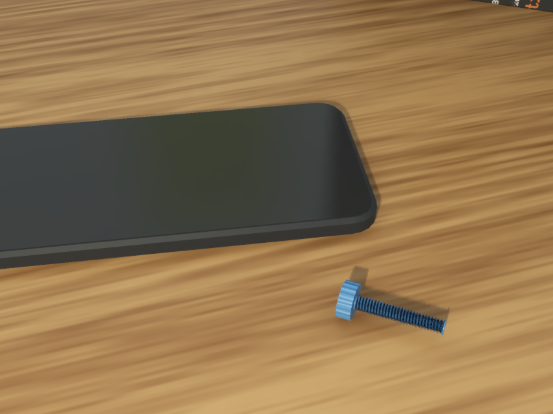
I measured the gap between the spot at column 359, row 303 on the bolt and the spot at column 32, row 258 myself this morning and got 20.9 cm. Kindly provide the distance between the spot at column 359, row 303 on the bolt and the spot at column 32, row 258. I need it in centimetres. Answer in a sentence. The vector from the spot at column 359, row 303 on the bolt to the spot at column 32, row 258 has a length of 20.9 cm.
